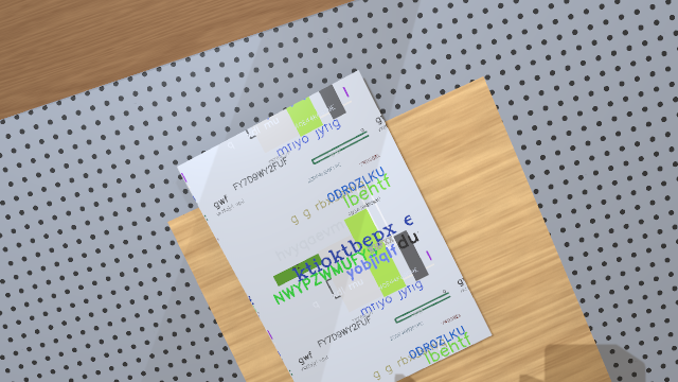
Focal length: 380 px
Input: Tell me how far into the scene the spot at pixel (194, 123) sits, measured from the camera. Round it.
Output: ~30 centimetres
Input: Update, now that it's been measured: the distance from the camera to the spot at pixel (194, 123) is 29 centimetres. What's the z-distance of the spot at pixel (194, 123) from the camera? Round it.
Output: 29 centimetres
